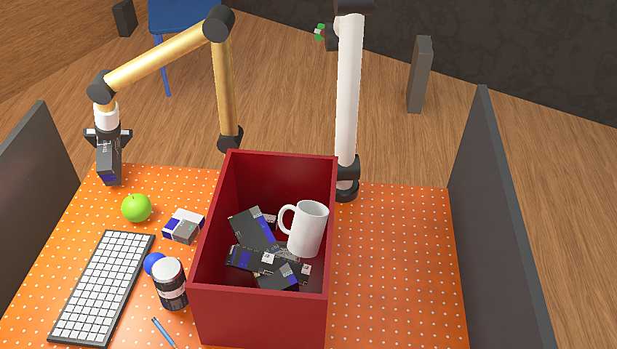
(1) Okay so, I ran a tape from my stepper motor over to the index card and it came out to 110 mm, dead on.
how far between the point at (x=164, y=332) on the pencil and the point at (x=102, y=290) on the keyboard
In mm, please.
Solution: 184 mm
